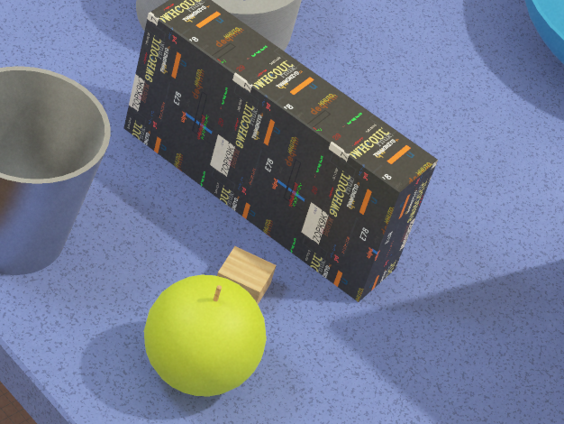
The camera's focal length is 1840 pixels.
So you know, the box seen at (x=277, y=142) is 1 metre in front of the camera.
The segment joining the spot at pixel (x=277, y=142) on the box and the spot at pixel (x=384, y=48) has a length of 0.2 metres.
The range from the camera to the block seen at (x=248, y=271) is 1.002 metres.
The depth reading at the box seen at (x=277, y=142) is 1 metre.
